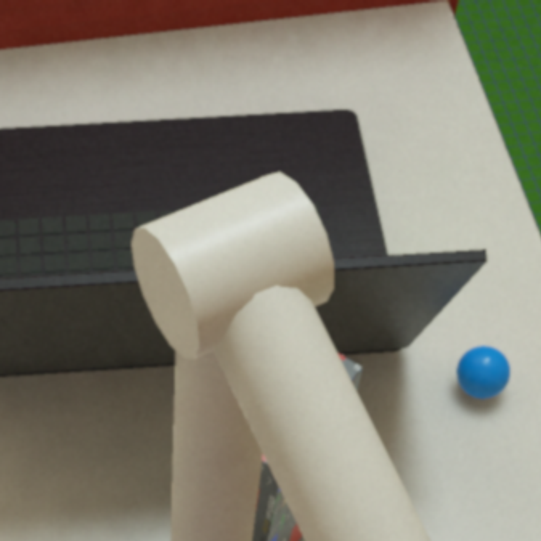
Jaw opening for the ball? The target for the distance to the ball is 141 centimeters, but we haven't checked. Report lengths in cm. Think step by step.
Depth ≈ 106.1 cm
Edge pixels: (456, 371), (509, 371)
Span in pixels = 509 - 456 = 53 px
Focal length ≈ 1440 px
Real span = depth × span in pixels / focal length = 106.1 × 53 / 1440 = 3.9 cm
